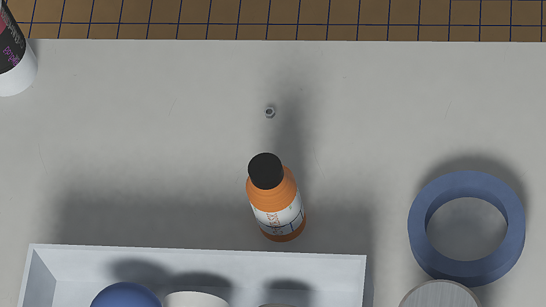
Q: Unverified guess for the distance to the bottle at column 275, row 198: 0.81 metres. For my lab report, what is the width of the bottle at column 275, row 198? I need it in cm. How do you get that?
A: Distance from the camera ~ 131.8 cm
Edges: (251, 204), (298, 189)
Apparent size = sqrt((298 - 251)**2 + (204 - 189)**2) = 49 px
Focal length ~ 1490 px
Real size = distance from the camera * apparent size / focal length = 131.8 * 49 / 1490 = 4.3 cm
